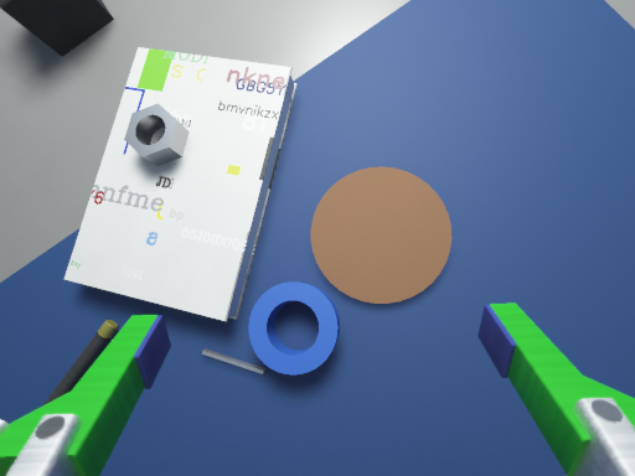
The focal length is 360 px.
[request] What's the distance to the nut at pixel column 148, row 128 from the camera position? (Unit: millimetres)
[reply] 243 mm
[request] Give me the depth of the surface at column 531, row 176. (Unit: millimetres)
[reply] 231 mm
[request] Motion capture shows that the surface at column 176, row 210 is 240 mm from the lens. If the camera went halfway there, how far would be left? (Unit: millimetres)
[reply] 120 mm
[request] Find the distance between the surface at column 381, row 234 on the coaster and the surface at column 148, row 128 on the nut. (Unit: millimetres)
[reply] 172 mm
